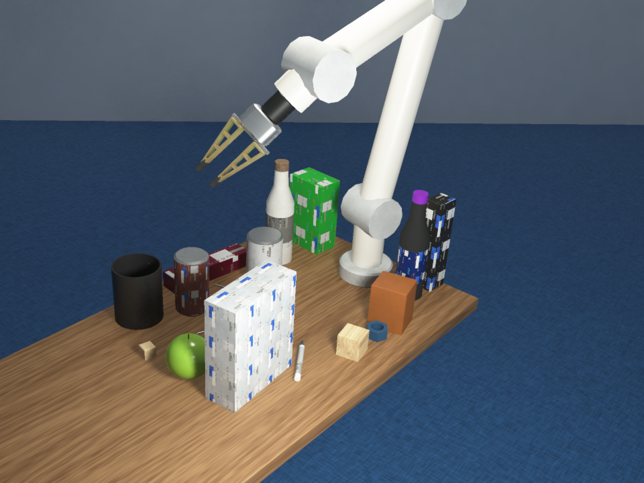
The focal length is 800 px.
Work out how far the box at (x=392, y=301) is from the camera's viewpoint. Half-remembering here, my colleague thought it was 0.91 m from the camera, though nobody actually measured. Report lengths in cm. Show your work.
Physical span: about 8.6 cm
Opposite edges: (369, 299), (413, 306)
Apparent span = sqrt((413 - 369)^2 + (306 - 299)^2) = 45 px
Distance = focal length * physical span / apparent span = 800 * 8.6 / 45 = 152.9 cm
